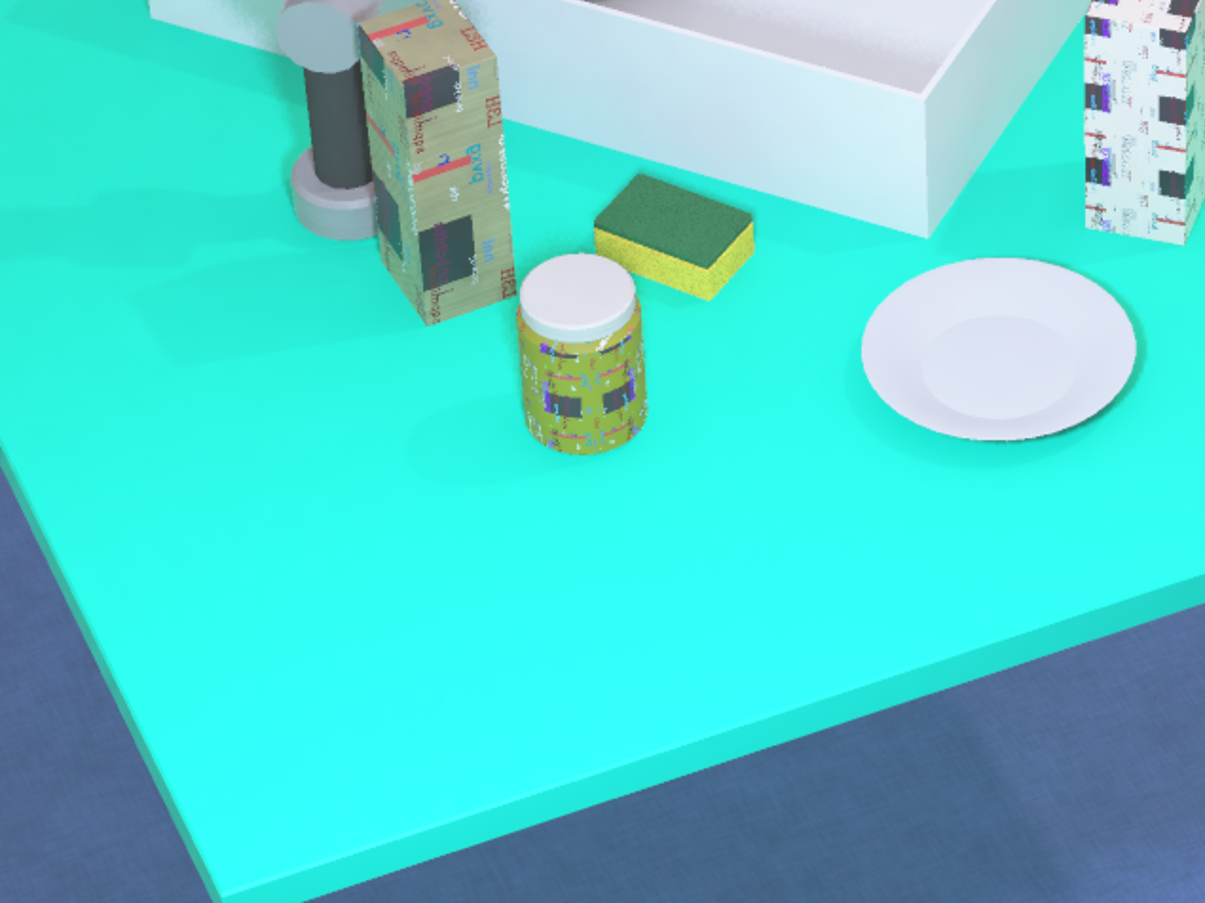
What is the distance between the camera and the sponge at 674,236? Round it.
Roughly 404 centimeters
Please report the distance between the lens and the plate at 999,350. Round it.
Roughly 399 centimeters
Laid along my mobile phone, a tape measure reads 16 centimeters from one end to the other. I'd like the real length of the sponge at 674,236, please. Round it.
Roughly 10 centimeters
